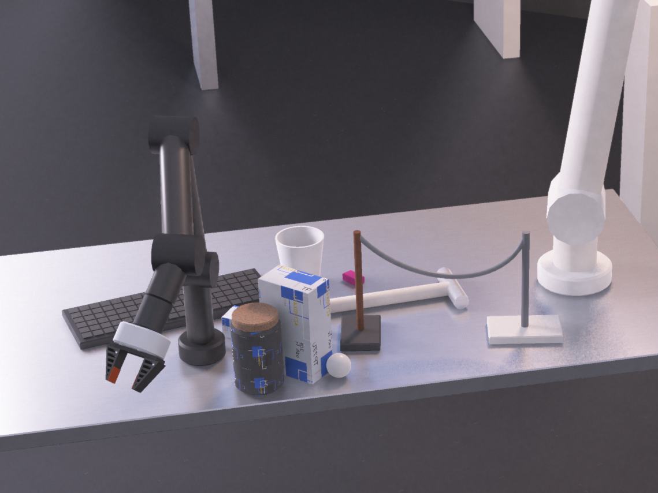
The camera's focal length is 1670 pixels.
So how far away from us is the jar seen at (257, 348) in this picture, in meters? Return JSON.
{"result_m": 2.61}

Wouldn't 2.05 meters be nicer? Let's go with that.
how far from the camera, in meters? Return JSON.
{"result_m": 2.61}

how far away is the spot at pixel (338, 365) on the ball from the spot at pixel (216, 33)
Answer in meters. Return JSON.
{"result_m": 3.52}

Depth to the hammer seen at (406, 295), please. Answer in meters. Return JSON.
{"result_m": 2.9}

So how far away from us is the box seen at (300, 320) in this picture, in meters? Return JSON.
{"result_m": 2.64}

